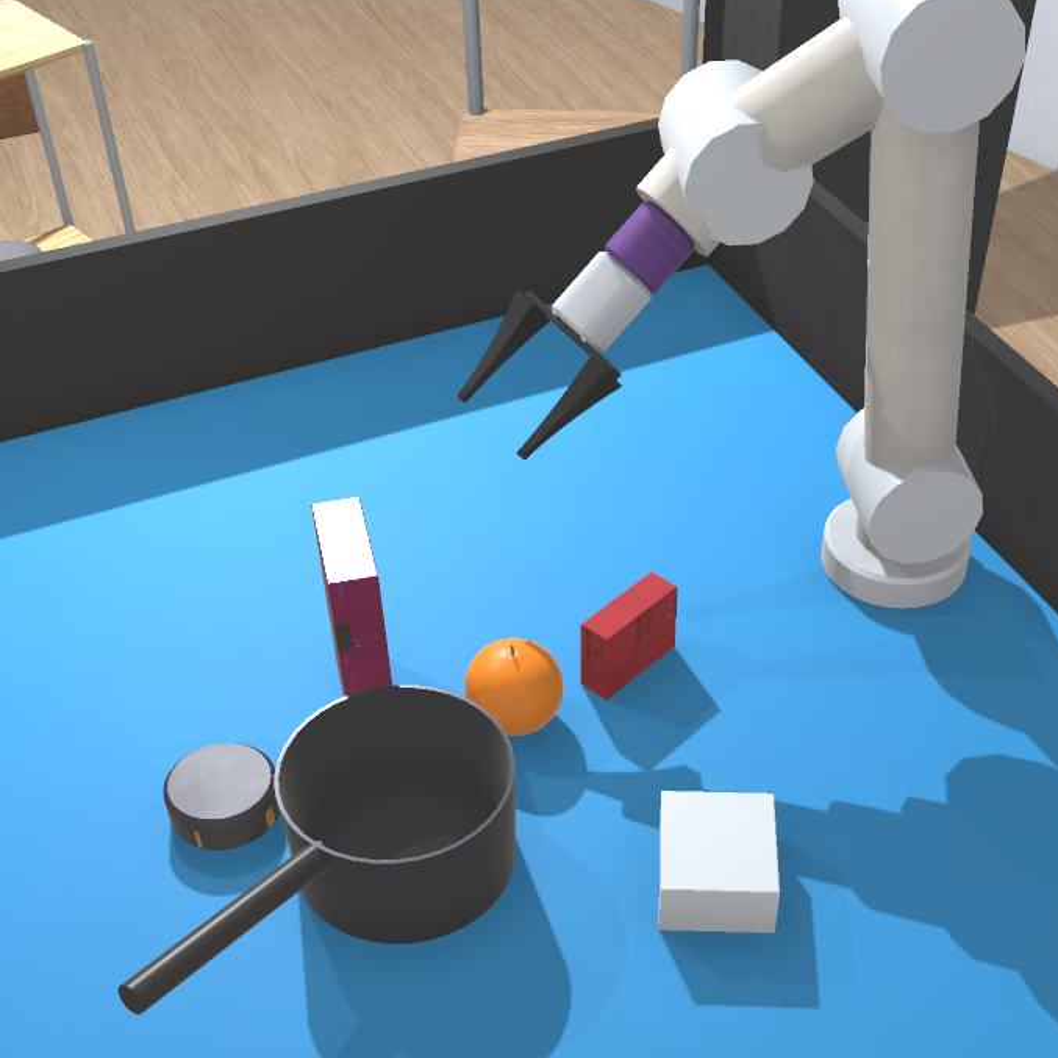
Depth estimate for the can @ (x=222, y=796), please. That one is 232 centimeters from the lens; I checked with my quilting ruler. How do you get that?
Depth ≈ 232.0 cm (your figure)
No estimate is needed, so the answer is 232.0 cm.
